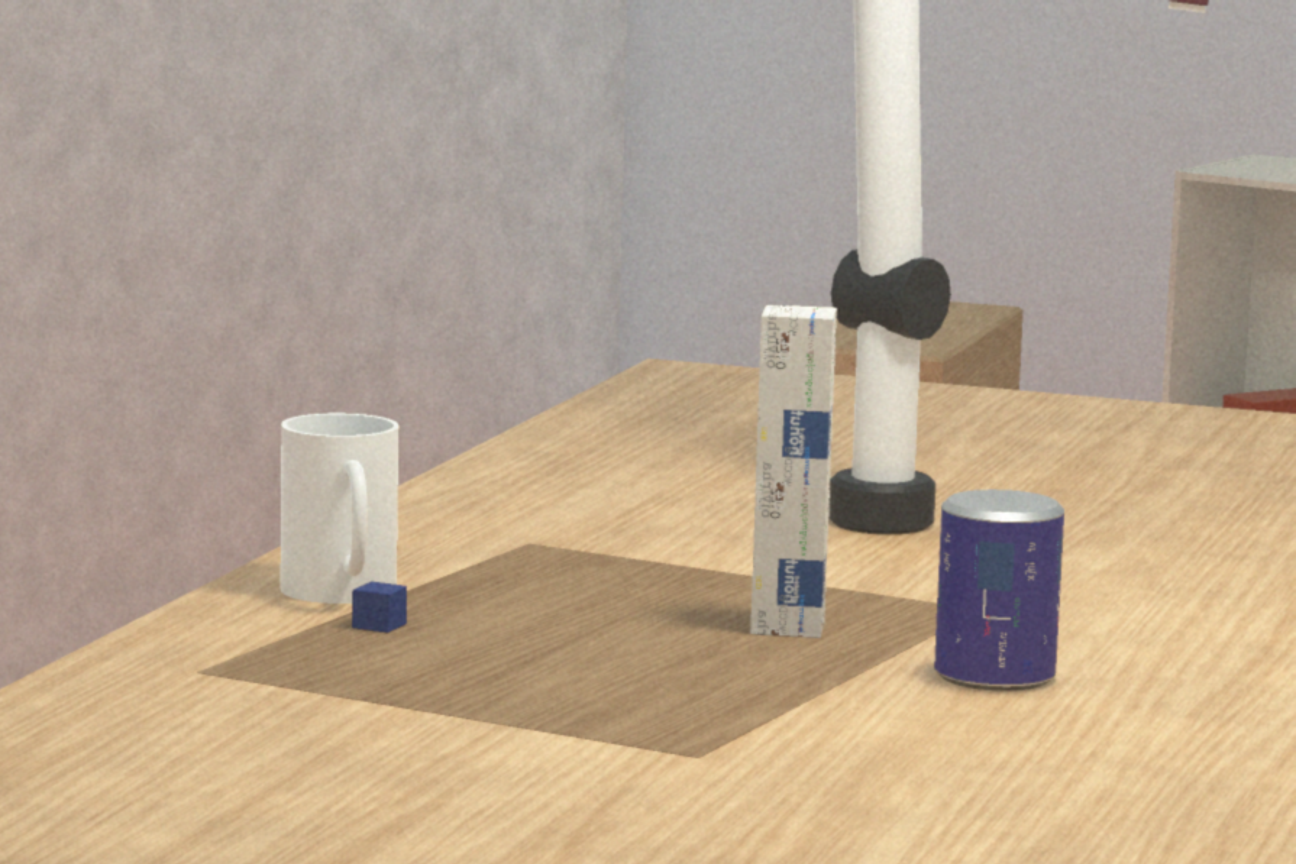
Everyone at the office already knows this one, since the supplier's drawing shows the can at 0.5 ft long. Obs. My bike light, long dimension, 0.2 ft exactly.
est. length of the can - 0.5 ft.
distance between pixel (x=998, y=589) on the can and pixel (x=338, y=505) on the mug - 1.8 ft.
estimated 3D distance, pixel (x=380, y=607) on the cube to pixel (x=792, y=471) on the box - 1.1 ft.
